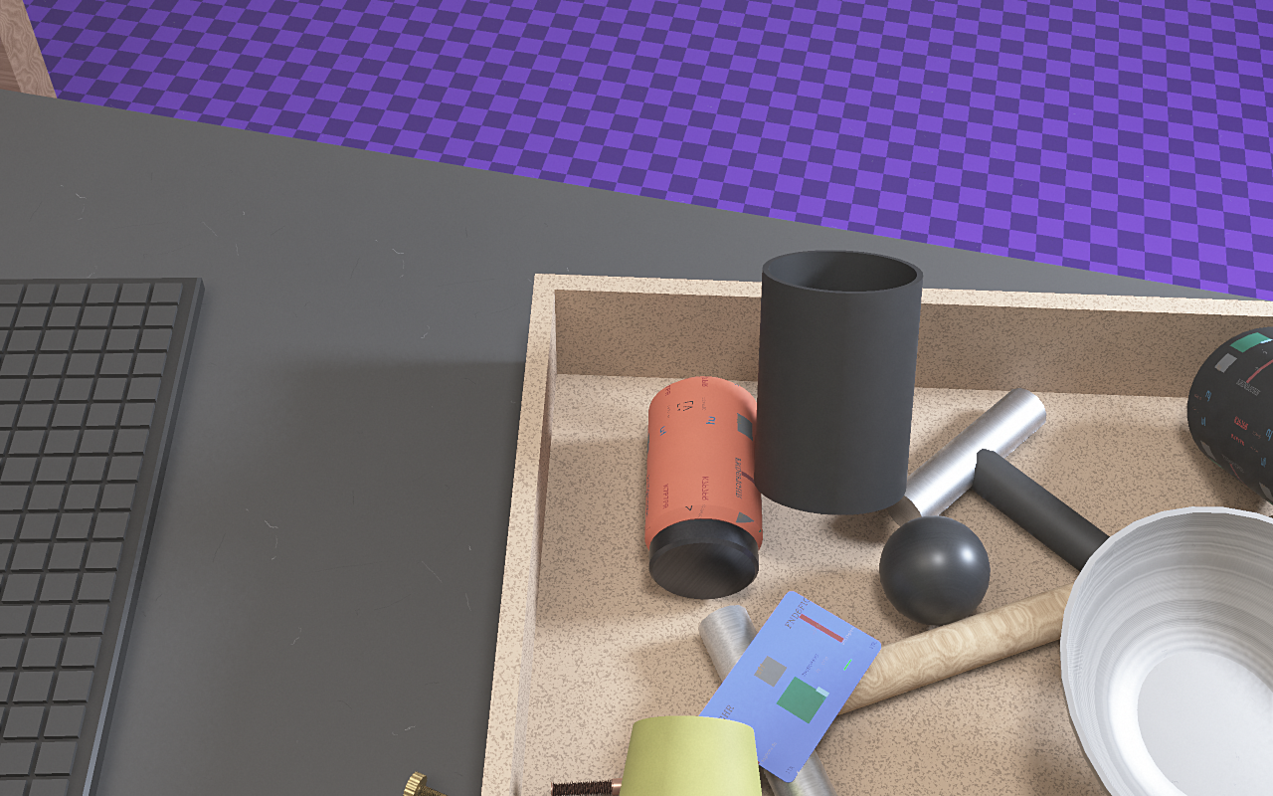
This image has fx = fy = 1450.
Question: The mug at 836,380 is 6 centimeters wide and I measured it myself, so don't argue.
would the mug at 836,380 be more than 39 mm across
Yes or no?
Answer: Yes

